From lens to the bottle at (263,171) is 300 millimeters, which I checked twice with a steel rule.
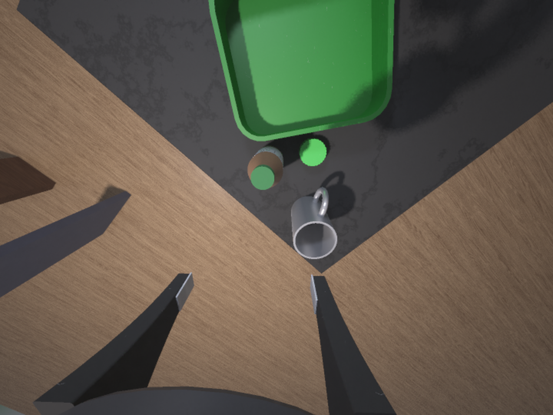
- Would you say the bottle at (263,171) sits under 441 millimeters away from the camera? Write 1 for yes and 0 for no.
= 1
